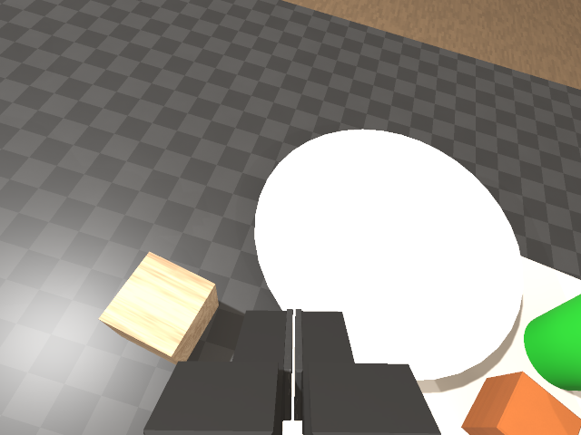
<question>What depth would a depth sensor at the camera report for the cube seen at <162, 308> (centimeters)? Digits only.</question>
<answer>18.4</answer>
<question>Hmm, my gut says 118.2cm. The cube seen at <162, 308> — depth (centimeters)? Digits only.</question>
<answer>18.4</answer>
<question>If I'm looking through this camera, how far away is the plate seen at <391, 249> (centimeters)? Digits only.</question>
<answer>25.9</answer>
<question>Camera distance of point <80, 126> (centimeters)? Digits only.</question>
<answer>28.5</answer>
